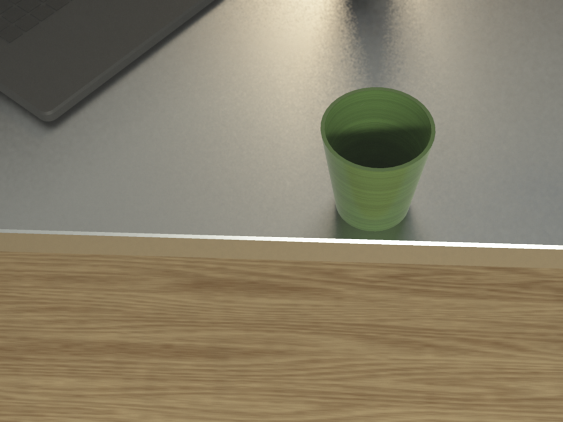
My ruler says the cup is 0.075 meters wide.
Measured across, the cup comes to 0.075 meters.
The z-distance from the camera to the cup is 0.753 meters.
